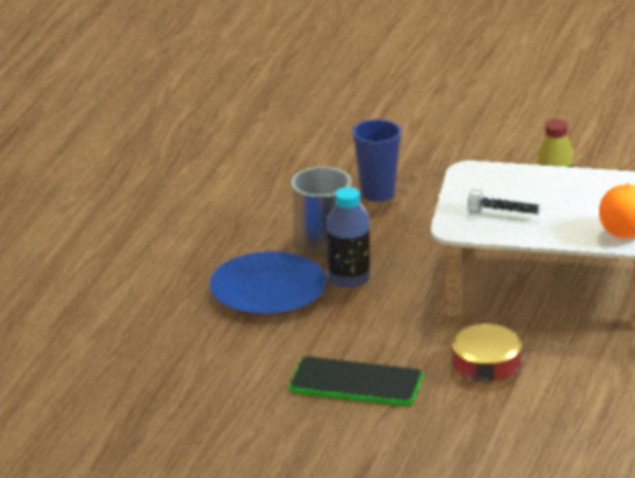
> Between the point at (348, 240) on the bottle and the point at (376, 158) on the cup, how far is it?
0.22 meters
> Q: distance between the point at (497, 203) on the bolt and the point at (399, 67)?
0.66 meters
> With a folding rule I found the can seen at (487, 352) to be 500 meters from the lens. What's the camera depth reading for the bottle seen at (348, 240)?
3.56 meters
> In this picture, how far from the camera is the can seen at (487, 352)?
Roughly 3.4 meters. The 500 meters figure must have the wrong number or unit.
